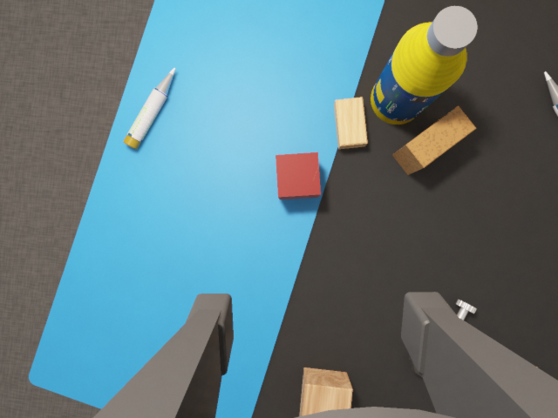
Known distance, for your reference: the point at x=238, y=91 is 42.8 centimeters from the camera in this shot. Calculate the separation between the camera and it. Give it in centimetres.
42.8 centimetres
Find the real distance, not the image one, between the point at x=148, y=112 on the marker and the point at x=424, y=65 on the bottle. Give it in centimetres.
~27.7 centimetres
